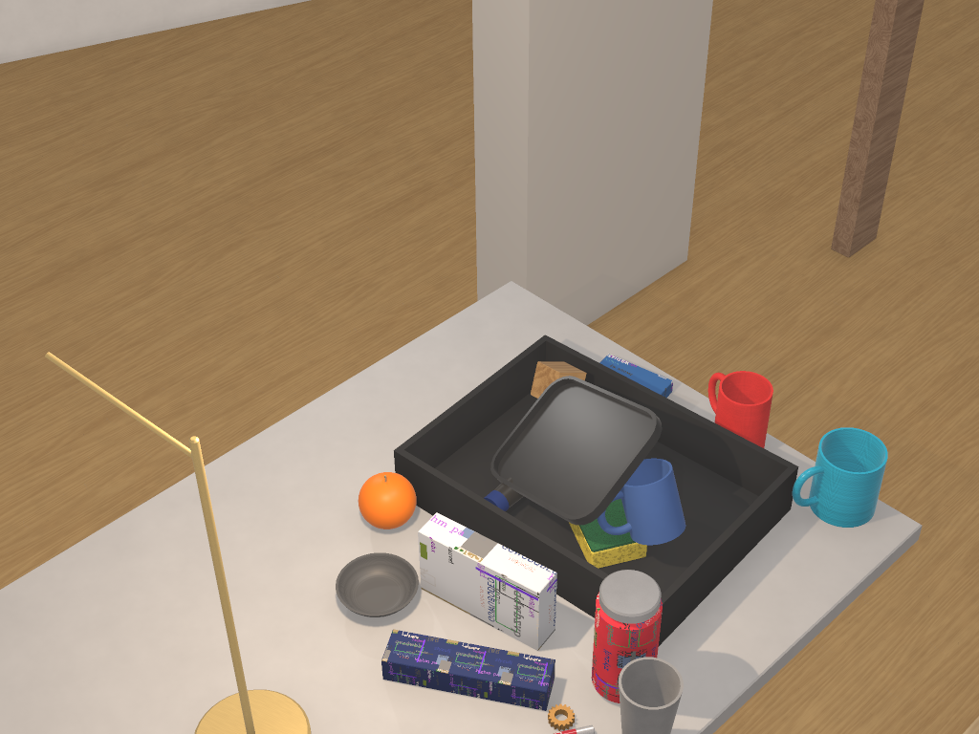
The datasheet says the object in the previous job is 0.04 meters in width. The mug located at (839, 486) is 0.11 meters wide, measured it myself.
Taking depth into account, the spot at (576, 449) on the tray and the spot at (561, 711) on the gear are 0.41 meters apart.
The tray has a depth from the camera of 2.15 meters.
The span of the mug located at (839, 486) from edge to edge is 0.11 meters.
